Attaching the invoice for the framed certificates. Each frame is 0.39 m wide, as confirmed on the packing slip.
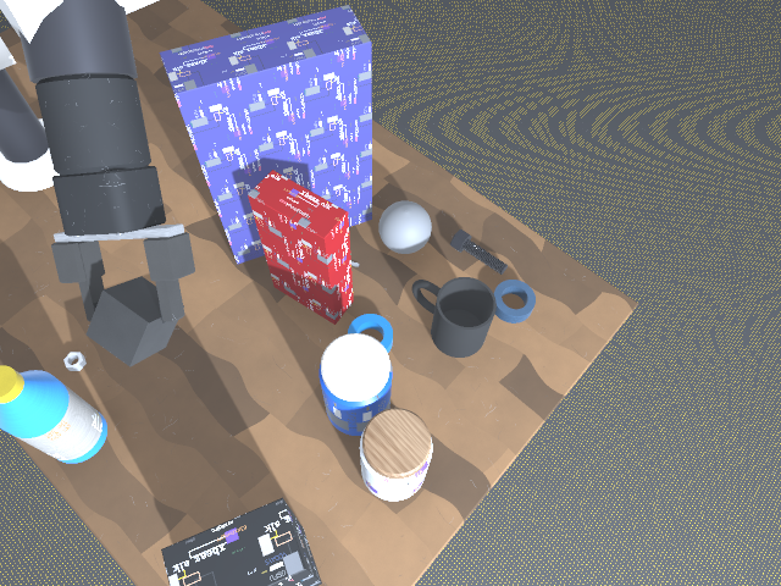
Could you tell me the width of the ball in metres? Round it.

0.06

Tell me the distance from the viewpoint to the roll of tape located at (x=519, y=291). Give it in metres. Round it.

0.76

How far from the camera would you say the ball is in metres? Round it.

0.74

